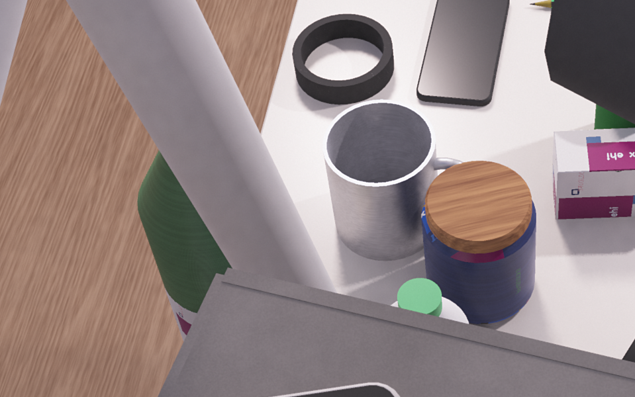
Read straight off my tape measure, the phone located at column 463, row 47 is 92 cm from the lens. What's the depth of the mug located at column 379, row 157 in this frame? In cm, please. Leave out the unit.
84.9

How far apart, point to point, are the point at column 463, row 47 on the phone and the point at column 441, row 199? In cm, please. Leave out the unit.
20

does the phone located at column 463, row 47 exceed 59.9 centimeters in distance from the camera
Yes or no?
yes

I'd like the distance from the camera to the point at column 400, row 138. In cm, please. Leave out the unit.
83.1

